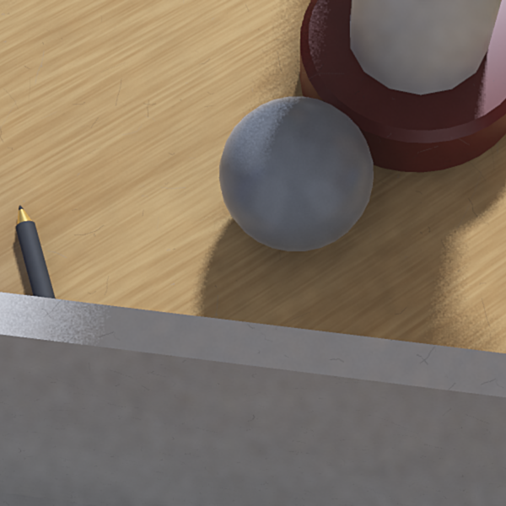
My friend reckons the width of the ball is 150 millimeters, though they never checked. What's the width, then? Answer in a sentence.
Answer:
It's about 64 millimeters across.
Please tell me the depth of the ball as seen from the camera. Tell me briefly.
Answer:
Approximately 408 millimeters.
